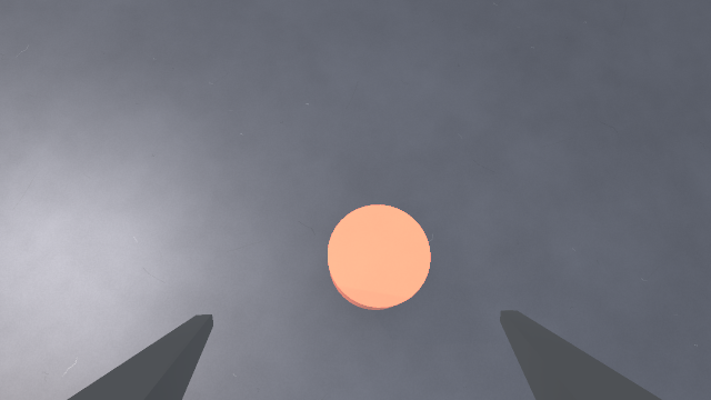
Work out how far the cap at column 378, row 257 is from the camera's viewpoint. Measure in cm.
18.8 cm.

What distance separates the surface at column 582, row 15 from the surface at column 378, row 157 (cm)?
16.3 cm.

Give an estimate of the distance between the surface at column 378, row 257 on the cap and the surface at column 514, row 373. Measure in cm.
8.8 cm.

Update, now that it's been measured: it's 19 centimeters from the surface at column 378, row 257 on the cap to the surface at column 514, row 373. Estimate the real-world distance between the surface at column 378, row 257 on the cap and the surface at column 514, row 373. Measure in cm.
19 cm.

